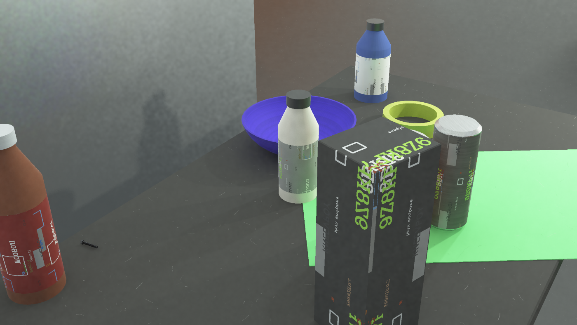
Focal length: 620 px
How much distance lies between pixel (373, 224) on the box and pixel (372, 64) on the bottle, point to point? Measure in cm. 59.5 cm
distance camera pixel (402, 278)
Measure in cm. 56.7 cm
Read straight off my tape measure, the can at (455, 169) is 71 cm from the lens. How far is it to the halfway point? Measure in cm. 35.5 cm
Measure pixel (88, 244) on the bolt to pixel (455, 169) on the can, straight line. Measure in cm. 43.3 cm
